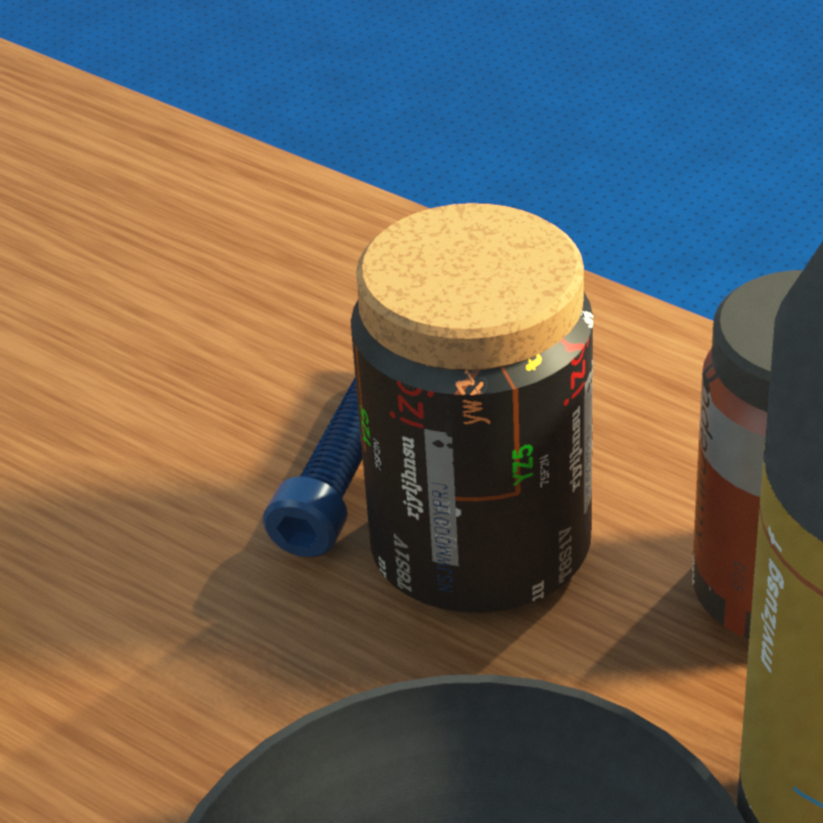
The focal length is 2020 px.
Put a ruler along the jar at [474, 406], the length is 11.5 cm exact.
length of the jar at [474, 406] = 11.5 cm
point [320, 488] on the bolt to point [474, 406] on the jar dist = 8.5 cm
